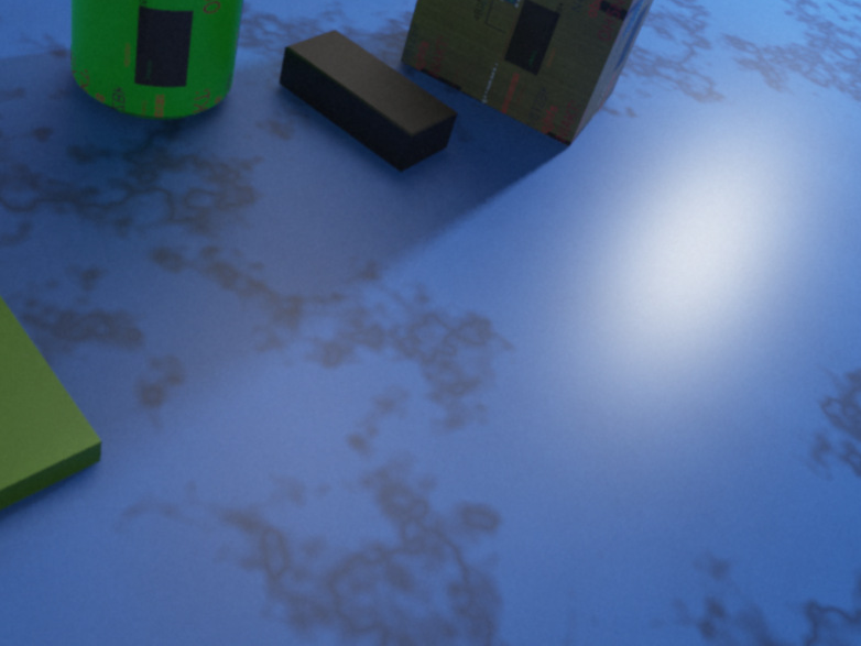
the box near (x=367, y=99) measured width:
1.4in.
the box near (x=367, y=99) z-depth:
15.4in.
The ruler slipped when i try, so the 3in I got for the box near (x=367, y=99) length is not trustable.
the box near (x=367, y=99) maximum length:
3.2in.
